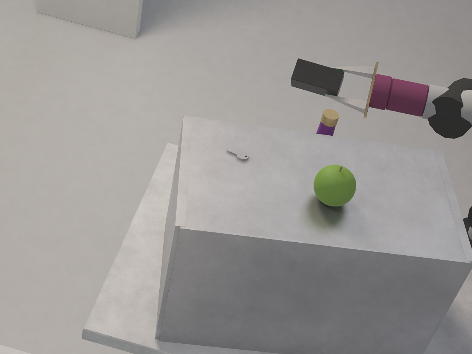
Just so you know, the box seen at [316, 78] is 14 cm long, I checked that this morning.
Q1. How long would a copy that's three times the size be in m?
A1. 0.42 m

